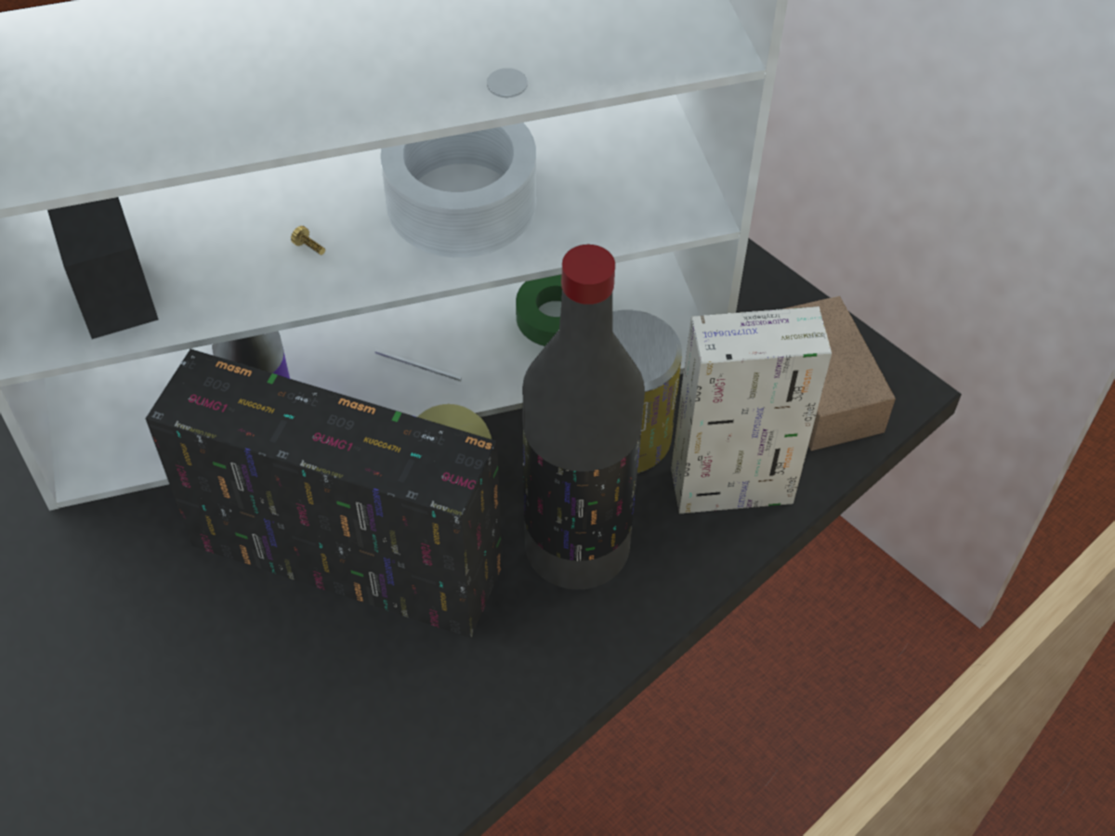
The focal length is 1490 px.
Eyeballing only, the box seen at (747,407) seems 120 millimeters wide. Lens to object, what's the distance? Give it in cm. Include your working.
Real span ≈ 9.1 cm
Edge pixels: (680, 401), (814, 418)
Span in the image = √((814 − 680)² + (418 − 401)²) = 135 px
Distance = focal length × real span ÷ span in the image = 1490 × 9.1 ÷ 135 = 100.4 cm
